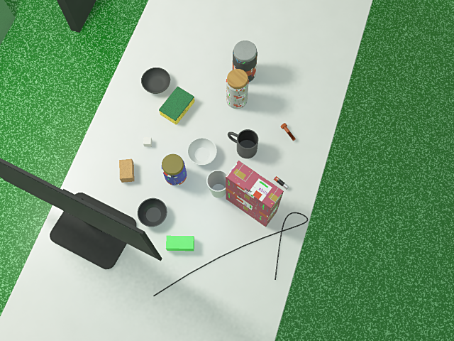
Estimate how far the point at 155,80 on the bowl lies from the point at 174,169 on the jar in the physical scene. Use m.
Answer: Around 0.37 meters.
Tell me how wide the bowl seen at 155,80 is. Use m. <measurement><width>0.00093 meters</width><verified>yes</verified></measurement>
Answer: I think there's been a mix-up: it looks like 0.09 meters, not 0.00093 meters.
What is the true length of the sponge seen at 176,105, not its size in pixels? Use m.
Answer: Around 0.11 meters.
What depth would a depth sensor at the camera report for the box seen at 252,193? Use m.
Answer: Around 1.36 meters.
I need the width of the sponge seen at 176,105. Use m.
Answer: Around 0.08 meters.
